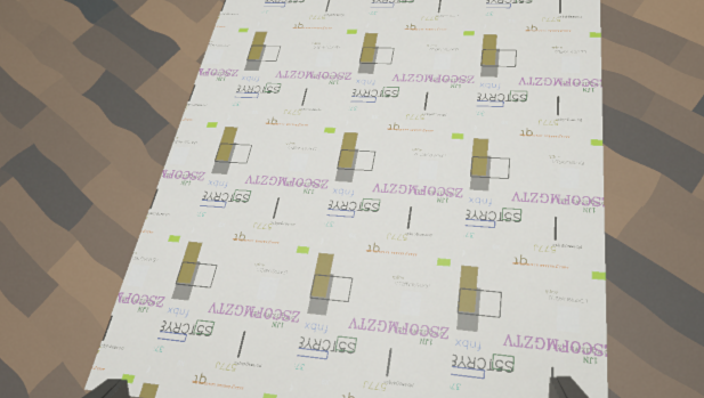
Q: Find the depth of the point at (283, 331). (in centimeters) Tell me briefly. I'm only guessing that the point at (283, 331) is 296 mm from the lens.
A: Depth: 22.8 cm.
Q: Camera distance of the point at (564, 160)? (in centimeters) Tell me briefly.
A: Around 23.4 cm.
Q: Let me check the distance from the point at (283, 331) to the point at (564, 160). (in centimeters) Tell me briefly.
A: 14.4 cm
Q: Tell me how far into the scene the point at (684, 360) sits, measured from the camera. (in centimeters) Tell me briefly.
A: That's 18.9 cm.
